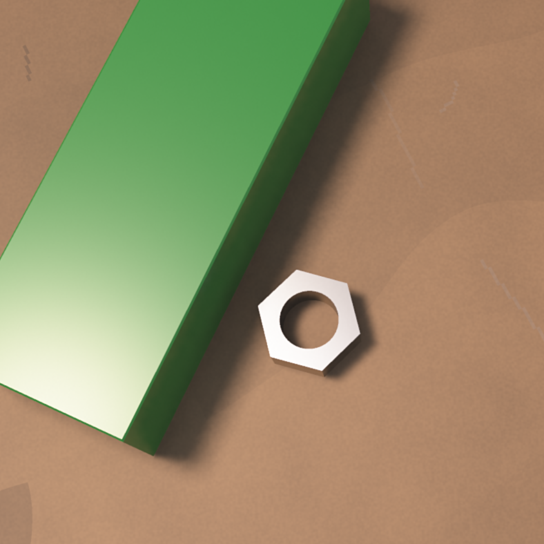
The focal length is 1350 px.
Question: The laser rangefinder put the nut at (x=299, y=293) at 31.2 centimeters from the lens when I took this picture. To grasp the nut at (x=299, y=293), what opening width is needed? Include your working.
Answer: Depth = 31.2 cm (from the question)
Endpoints: (265, 334), (354, 312)
Size in pixels = sqrt((354 - 265)^2 + (334 - 312)^2) = 92 px
Actual size = depth * size in pixels / focal length = 31.2 * 92 / 1350 = 2.1 cm
